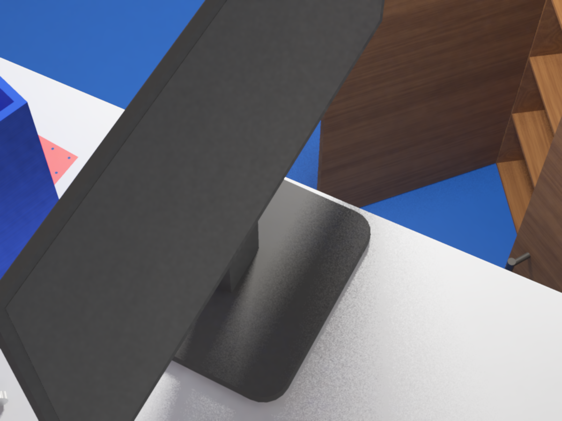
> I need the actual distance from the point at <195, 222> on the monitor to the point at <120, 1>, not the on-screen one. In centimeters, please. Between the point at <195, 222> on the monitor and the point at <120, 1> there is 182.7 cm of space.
It's 182.7 cm, as stated.
